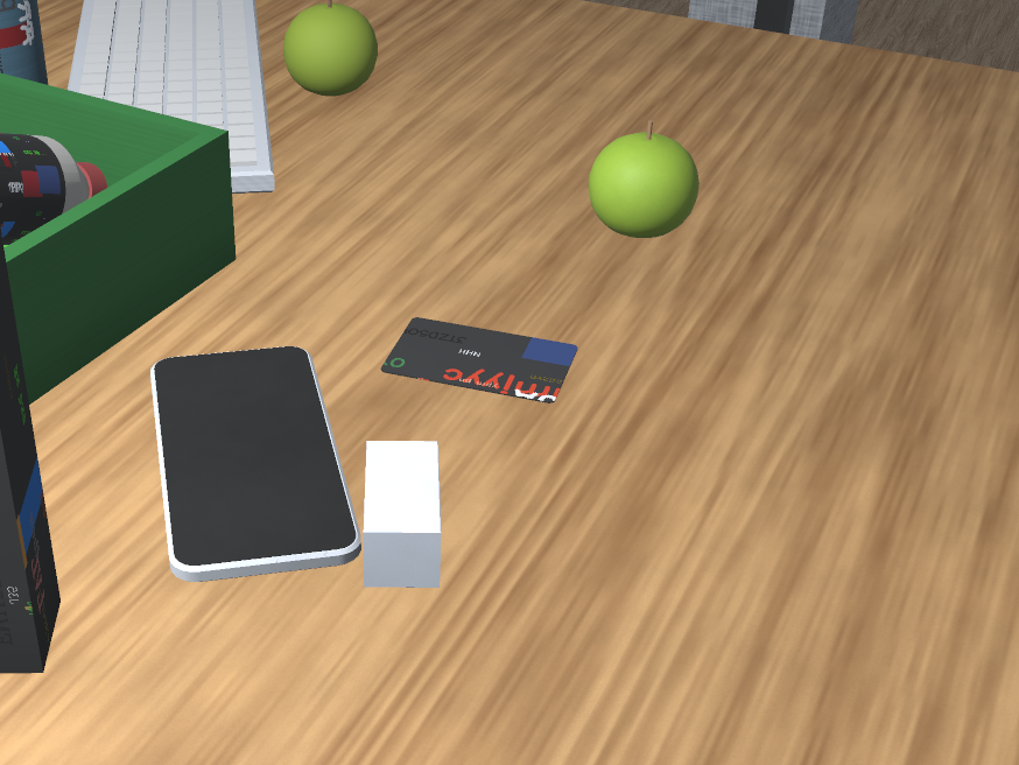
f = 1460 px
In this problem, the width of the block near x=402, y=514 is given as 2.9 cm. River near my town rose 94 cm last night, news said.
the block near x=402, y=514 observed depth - 55.7 cm
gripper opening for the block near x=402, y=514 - 2.9 cm
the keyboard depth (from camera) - 100.2 cm
